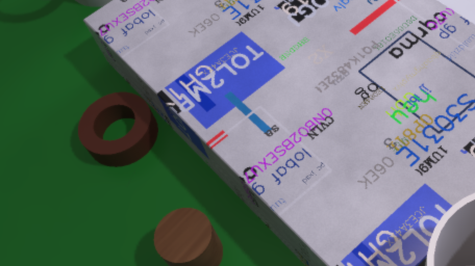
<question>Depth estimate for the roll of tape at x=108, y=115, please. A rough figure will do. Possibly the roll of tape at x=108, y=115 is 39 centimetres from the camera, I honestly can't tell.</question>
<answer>The roll of tape at x=108, y=115 has a depth from the camera of 47 centimetres.</answer>
